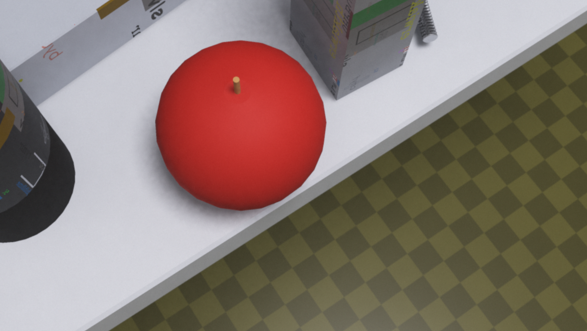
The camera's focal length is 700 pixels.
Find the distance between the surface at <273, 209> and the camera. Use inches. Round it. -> about 13 in
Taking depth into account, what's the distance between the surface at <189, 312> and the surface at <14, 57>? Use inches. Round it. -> about 26 in
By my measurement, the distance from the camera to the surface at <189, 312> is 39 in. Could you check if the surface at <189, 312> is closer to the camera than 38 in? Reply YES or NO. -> NO
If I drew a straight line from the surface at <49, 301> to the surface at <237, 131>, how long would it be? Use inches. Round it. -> about 5 in
